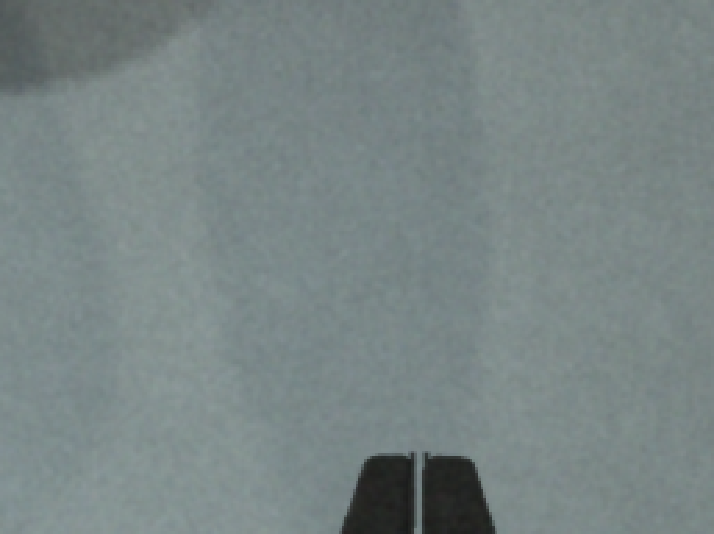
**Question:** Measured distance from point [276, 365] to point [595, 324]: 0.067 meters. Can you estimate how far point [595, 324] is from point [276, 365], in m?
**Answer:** 0.067

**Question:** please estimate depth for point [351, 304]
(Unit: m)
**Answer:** 0.219

